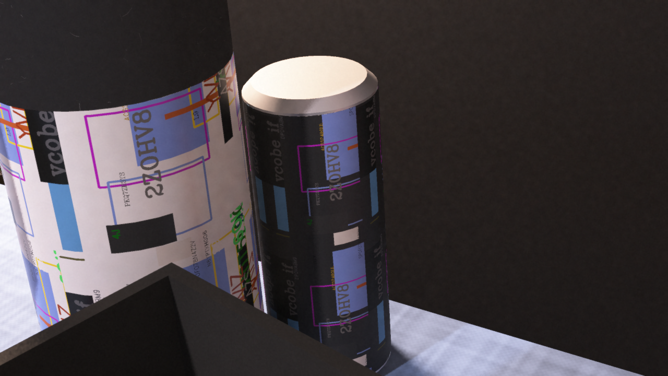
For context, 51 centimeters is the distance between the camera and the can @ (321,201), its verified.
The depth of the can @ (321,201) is 51 centimeters.
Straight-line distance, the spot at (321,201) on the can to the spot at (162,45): 13 centimeters.
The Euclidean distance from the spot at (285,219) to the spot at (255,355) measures 16 centimeters.
